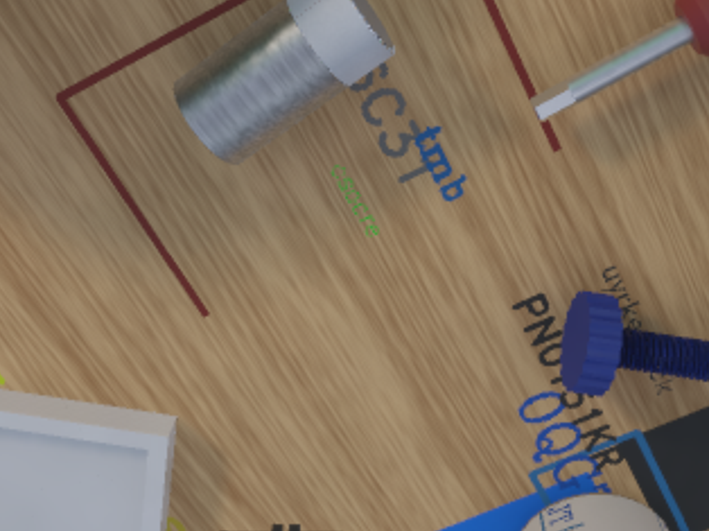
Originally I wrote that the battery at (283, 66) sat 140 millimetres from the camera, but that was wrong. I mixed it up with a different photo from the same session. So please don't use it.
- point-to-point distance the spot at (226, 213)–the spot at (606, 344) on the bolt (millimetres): 111
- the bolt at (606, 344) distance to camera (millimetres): 232
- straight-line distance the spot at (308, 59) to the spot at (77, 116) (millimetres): 74
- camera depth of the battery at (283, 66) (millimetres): 207
